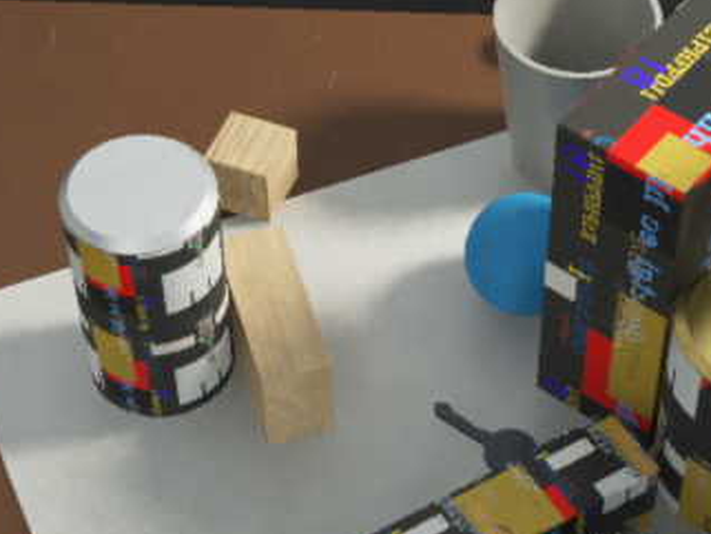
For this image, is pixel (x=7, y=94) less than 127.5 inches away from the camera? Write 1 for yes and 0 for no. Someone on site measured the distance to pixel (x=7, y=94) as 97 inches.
1
